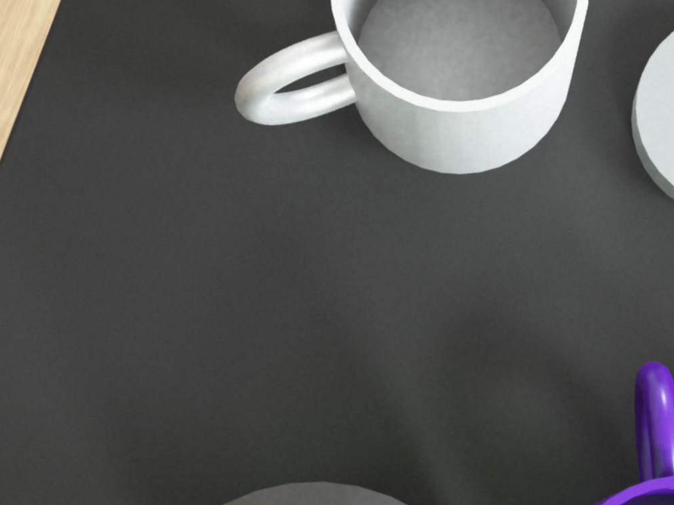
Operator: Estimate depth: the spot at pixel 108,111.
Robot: The z-distance from the camera to the spot at pixel 108,111 is 28.8 inches.
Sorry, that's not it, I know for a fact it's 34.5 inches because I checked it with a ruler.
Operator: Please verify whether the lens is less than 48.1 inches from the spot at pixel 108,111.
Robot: Yes.
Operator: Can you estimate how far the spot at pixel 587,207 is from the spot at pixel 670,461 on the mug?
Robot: The spot at pixel 670,461 on the mug and the spot at pixel 587,207 are 5.4 inches apart.
